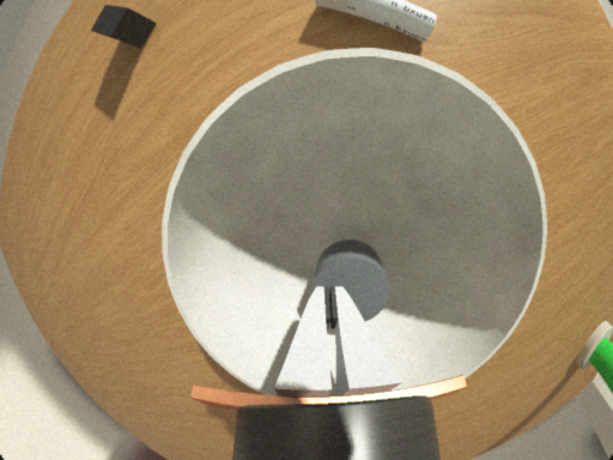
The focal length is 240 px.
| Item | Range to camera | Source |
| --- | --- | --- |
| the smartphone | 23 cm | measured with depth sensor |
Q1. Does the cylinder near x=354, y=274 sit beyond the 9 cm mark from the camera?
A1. Yes.

